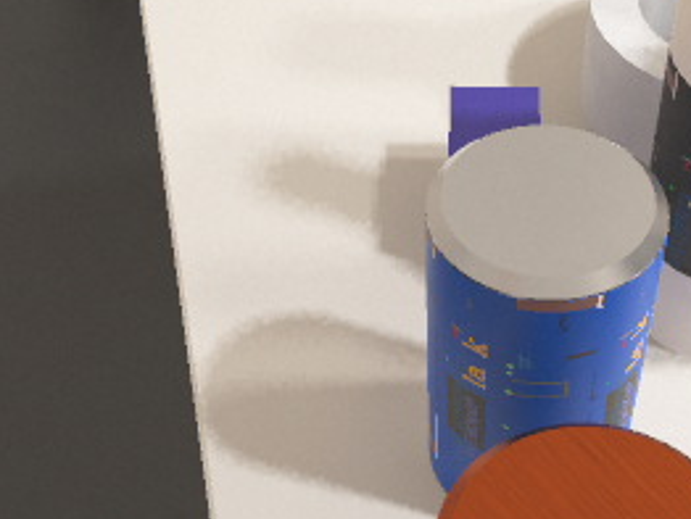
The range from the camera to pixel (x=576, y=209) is 35.4 centimetres.
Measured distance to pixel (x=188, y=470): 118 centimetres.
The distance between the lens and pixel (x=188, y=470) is 118 centimetres.
